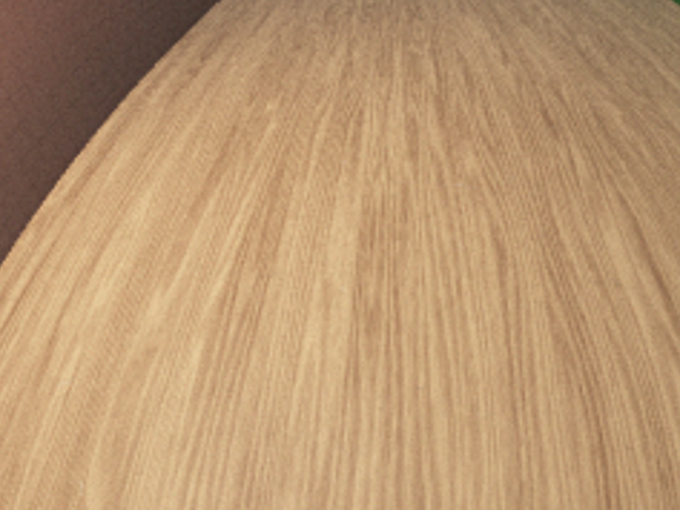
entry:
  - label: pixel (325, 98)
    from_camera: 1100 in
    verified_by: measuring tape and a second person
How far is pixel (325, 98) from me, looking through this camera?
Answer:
About 17.6 in, going by the photo. Is 1100 in a typo?
